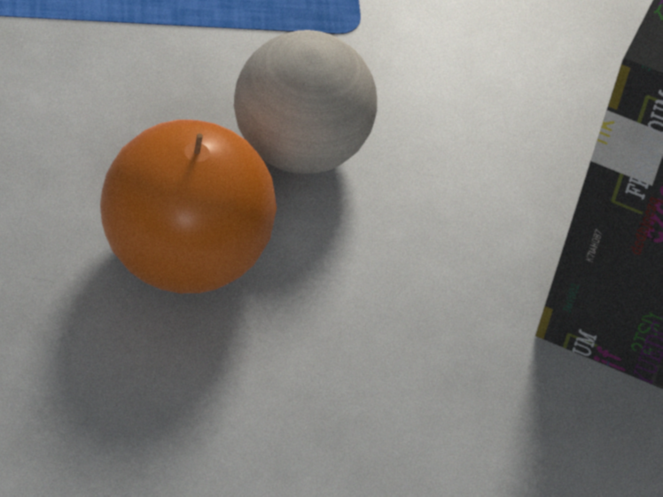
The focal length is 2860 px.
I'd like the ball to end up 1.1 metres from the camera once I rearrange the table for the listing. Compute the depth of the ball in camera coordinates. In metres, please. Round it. 1.2
